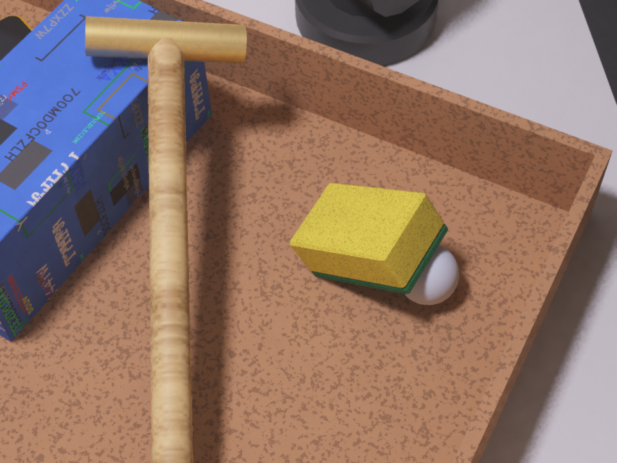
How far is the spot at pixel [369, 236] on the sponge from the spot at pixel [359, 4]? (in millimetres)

roughly 236 mm

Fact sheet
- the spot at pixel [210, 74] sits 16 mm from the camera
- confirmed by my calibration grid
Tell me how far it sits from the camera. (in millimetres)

It looks closer to 901 mm, so I'd double-check that 16 mm.

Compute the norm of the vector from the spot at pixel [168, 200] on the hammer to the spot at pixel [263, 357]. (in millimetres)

roughly 129 mm

